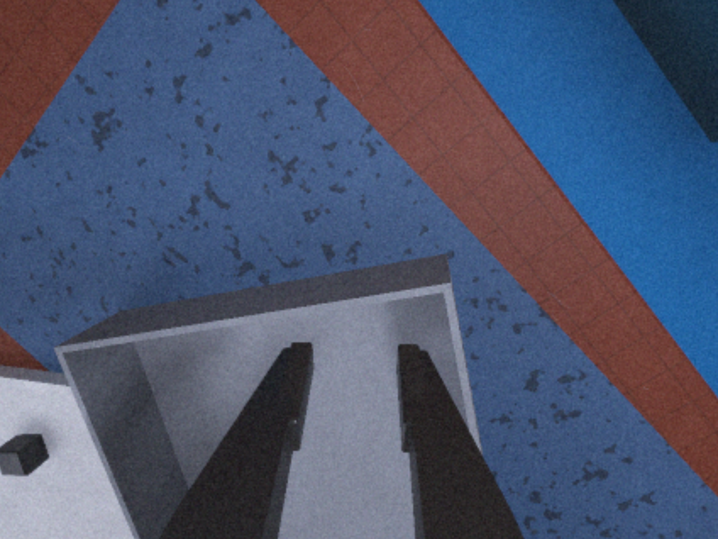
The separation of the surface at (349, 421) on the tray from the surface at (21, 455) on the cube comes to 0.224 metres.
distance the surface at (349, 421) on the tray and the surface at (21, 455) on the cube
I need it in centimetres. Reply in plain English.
22.4 centimeters

